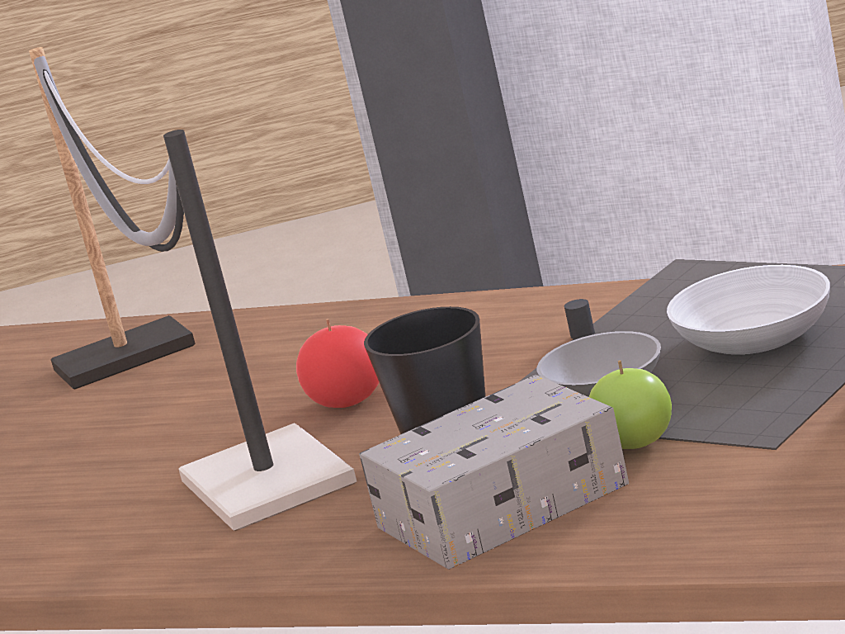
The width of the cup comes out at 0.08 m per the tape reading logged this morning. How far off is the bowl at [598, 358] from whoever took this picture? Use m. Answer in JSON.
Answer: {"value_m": 1.86}
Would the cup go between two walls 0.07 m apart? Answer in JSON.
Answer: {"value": false}
